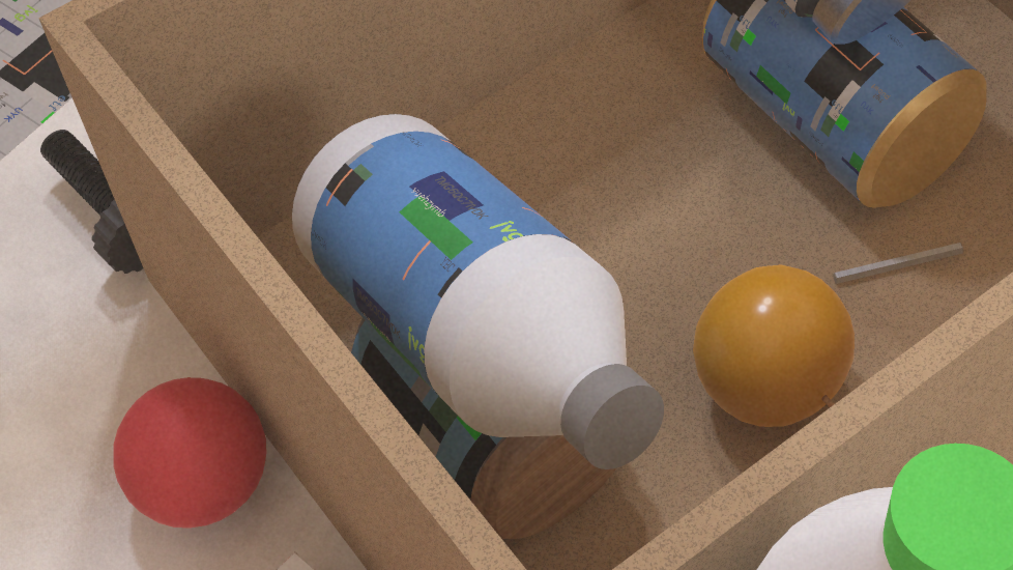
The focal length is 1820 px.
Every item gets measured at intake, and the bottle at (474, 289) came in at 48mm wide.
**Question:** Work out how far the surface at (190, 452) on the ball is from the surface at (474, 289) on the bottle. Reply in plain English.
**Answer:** Straight line: 120mm.

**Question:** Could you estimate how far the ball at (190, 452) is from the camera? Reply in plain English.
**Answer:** 496mm from the camera.

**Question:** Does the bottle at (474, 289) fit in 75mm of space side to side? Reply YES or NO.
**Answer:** YES

